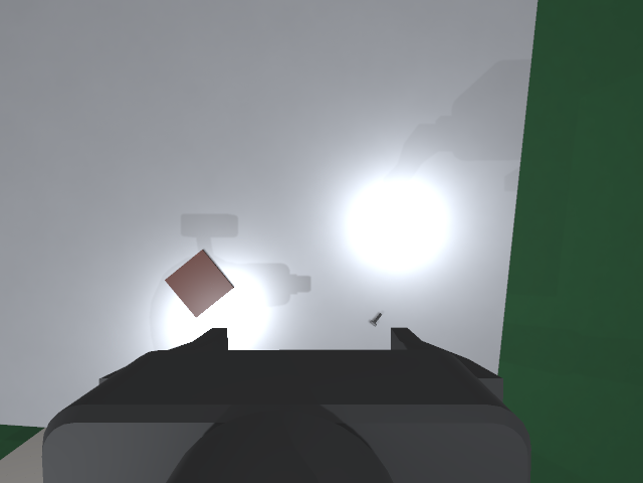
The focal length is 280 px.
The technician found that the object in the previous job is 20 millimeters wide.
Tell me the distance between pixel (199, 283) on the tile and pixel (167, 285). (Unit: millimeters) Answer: 45
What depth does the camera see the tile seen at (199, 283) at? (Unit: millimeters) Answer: 368
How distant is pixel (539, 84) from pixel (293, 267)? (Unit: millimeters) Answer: 1478
